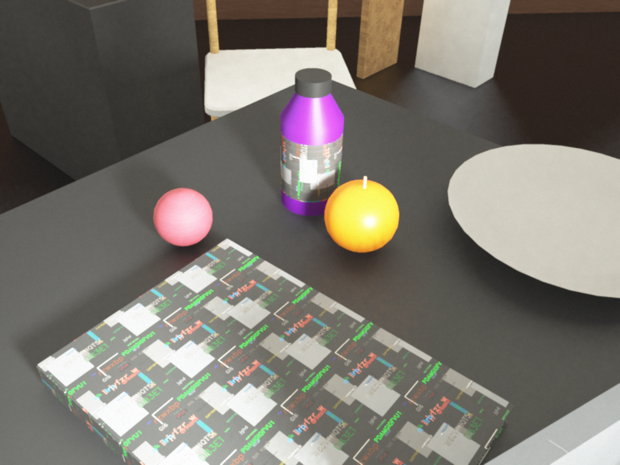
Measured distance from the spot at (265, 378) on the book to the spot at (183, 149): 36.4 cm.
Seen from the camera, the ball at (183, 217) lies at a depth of 52.6 cm.
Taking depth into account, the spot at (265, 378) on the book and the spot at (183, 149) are 36.4 cm apart.
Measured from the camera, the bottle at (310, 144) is 55.2 cm away.
